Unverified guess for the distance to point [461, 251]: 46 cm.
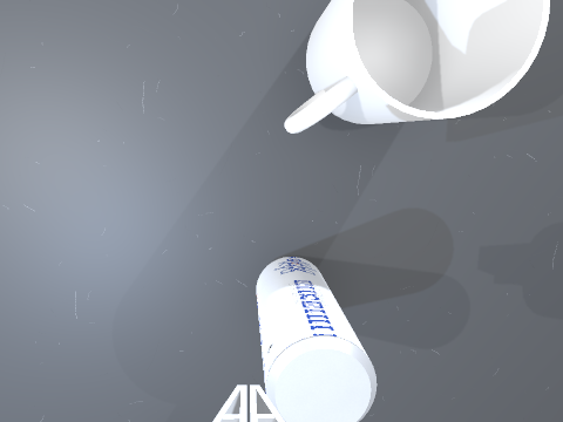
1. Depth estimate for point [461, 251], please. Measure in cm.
about 33.2 cm
